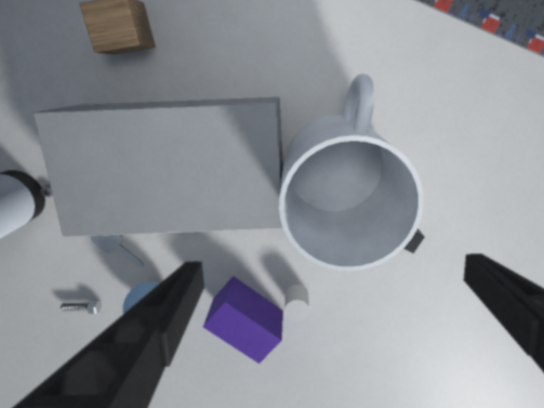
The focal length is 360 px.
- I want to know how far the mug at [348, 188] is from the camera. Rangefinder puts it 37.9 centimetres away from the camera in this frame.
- 37.9 centimetres
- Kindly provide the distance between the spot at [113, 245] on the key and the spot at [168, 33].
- ~23.8 centimetres
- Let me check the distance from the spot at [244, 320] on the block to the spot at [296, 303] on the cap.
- ~5.8 centimetres
